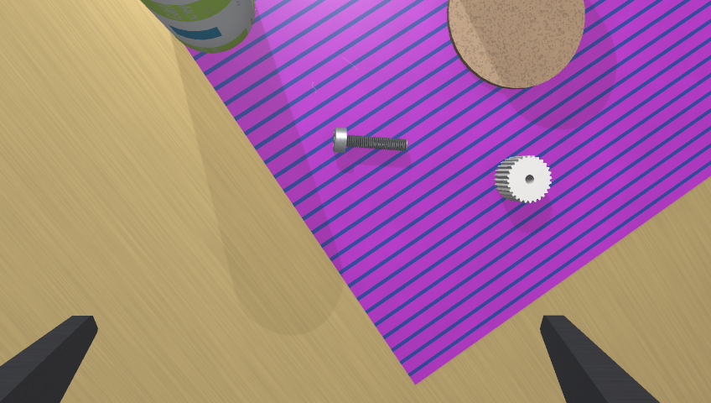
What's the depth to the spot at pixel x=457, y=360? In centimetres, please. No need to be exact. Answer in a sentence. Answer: I'd estimate 30 centimeters.
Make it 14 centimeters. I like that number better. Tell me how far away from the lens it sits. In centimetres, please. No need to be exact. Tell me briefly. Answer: Approximately 30 centimeters.
